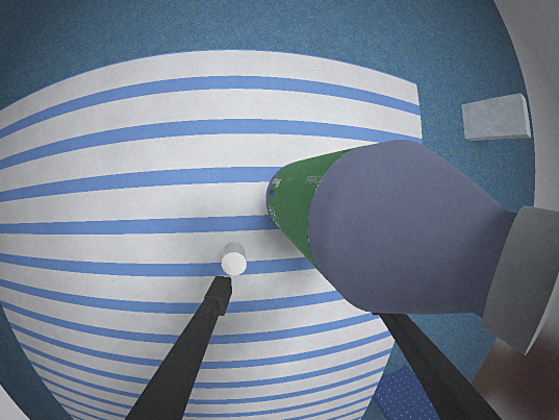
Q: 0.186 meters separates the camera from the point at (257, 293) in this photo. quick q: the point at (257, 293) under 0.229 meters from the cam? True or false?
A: true
